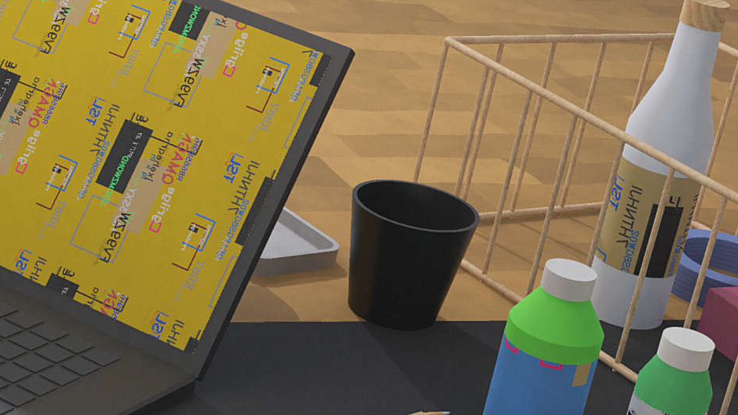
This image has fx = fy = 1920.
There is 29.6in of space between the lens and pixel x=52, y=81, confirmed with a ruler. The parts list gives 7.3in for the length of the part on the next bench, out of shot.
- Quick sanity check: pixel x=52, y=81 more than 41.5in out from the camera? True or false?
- False
